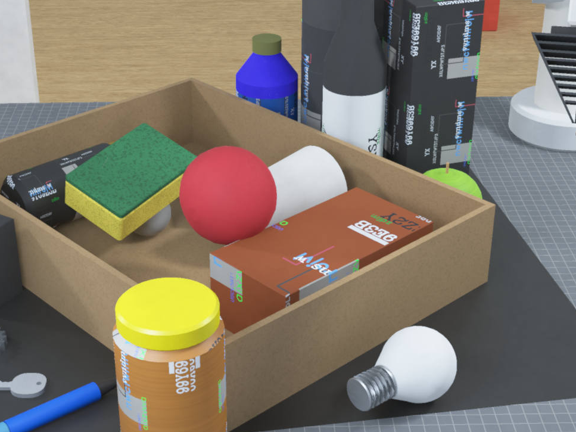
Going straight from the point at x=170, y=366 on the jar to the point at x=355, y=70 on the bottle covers 43 cm.
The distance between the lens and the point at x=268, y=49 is 111.2 cm.
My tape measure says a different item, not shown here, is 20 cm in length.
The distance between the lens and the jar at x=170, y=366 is 68.1 cm.
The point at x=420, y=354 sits 78.4 cm from the camera.
